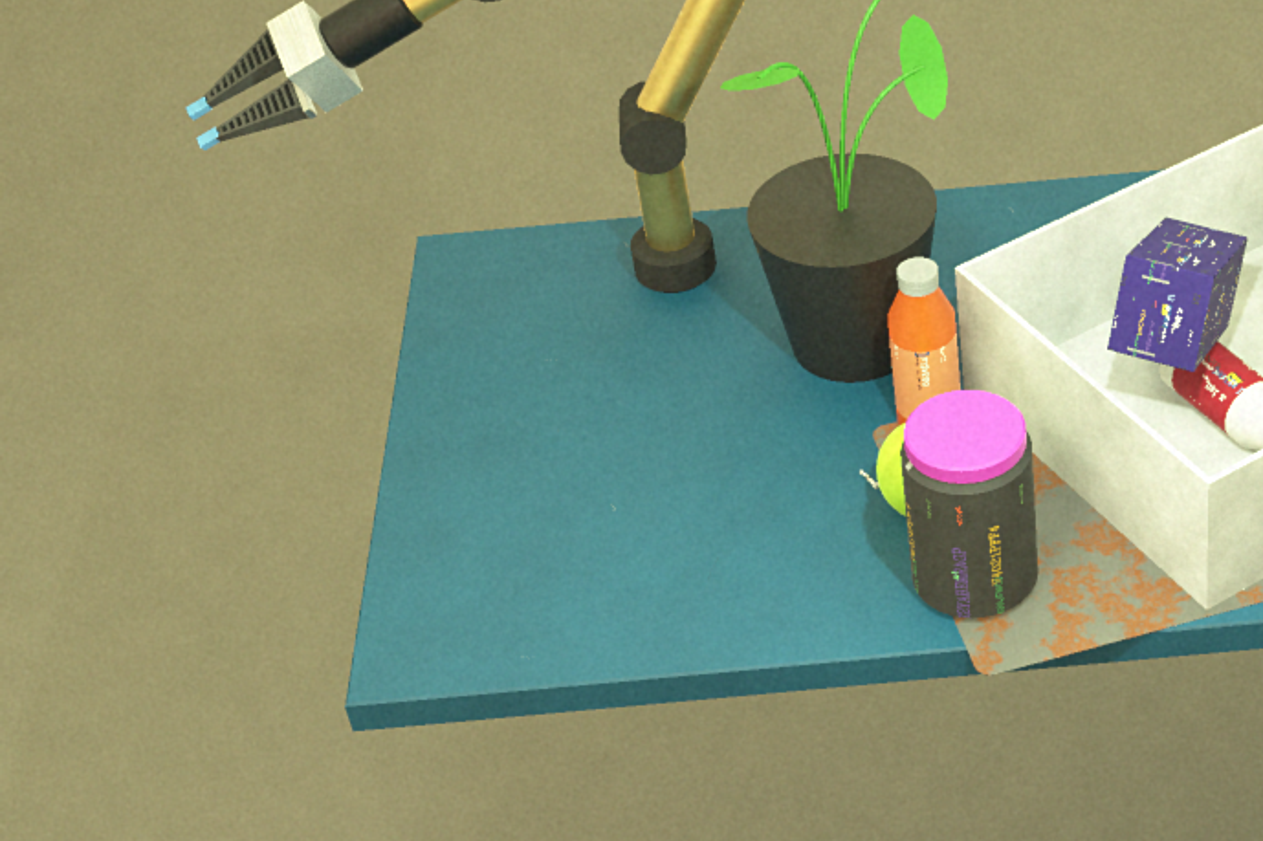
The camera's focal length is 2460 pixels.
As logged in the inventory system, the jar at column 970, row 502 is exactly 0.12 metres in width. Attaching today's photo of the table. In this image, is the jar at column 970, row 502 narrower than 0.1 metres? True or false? False
